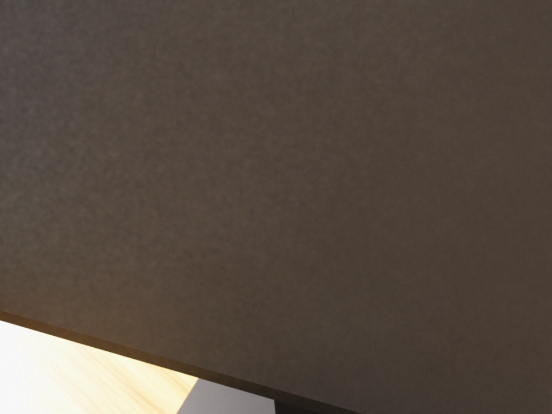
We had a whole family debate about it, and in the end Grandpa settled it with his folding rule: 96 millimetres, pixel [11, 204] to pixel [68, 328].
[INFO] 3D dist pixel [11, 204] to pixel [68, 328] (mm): 96
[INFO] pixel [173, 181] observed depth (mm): 560
